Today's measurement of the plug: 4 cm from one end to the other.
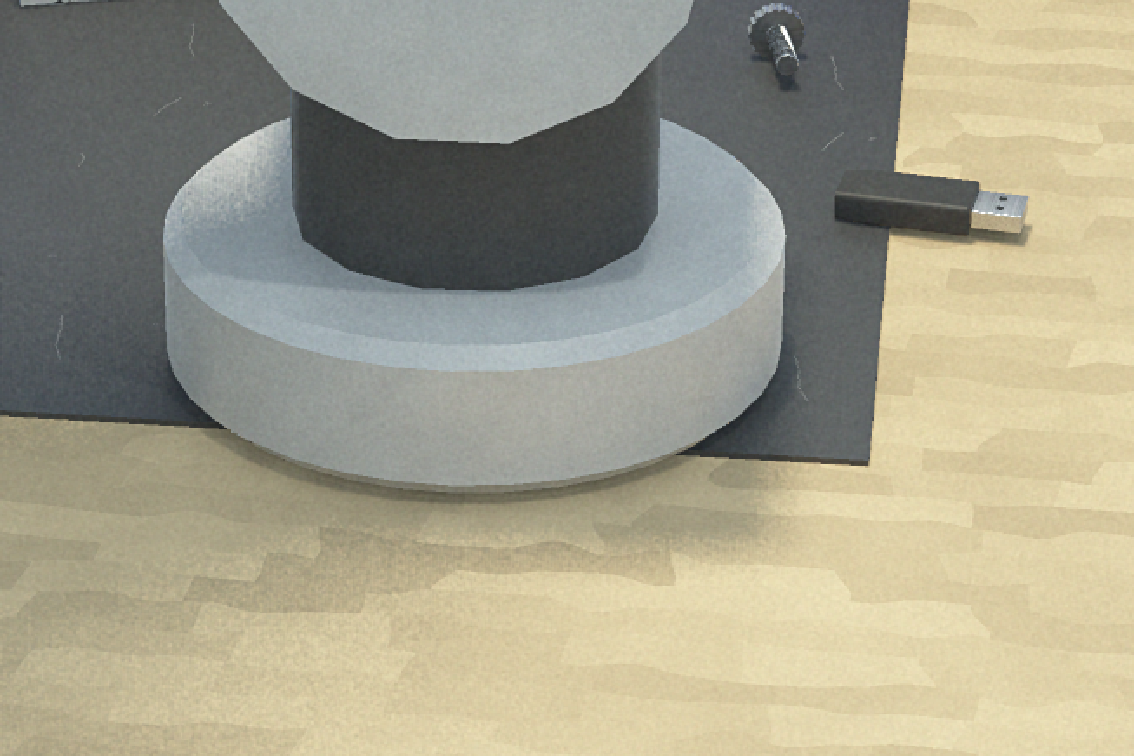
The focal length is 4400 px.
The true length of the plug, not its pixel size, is 4 cm.
